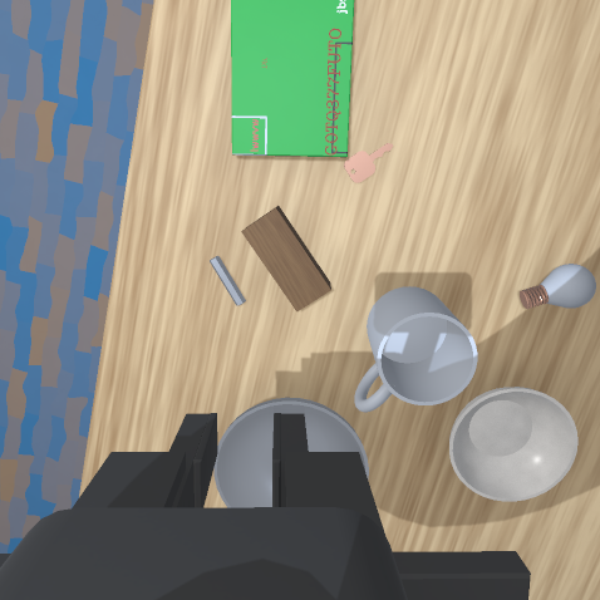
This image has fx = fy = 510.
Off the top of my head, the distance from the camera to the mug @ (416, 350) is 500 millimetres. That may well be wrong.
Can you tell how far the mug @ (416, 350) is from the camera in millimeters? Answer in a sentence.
Measured from the camera, the mug @ (416, 350) is 456 millimeters away.

